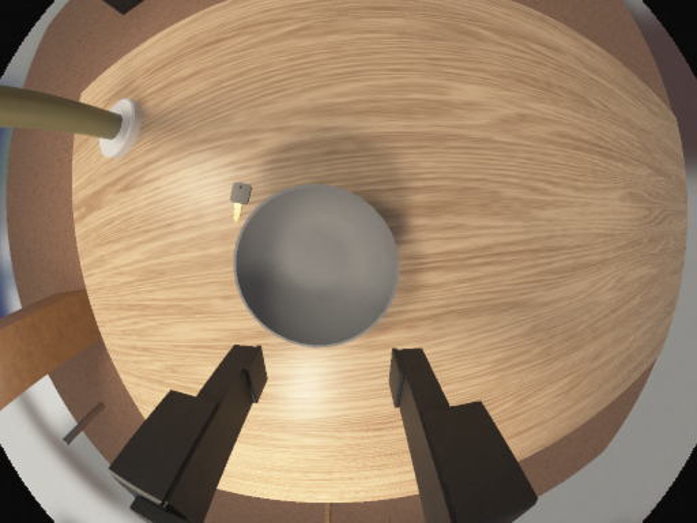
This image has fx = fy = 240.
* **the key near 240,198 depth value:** 237 mm.
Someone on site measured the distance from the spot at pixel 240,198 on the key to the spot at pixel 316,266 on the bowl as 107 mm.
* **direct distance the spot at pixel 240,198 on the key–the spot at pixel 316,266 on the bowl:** 107 mm.
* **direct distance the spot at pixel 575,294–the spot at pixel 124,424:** 2933 mm.
